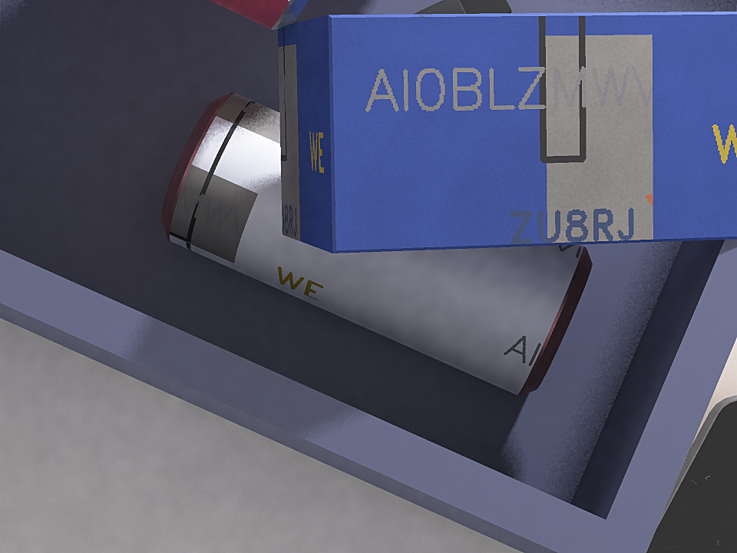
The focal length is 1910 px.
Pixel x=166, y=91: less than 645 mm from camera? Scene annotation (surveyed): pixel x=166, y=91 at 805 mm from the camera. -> no
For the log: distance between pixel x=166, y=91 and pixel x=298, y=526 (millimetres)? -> 191 mm
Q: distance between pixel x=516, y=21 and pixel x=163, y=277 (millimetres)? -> 230 mm
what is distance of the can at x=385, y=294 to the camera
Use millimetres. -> 735 mm
